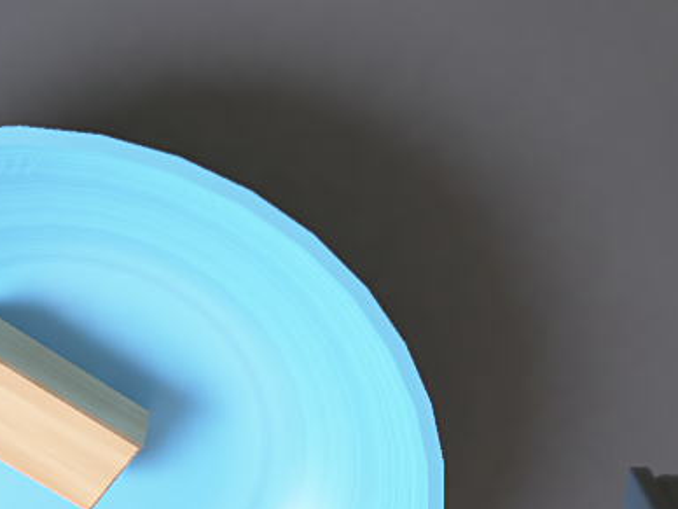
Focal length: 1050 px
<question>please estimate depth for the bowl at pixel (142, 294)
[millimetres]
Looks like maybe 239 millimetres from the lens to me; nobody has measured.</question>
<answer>207 millimetres</answer>
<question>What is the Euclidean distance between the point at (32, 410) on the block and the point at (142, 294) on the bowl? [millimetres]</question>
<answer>31 millimetres</answer>
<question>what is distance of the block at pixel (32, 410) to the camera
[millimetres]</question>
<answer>199 millimetres</answer>
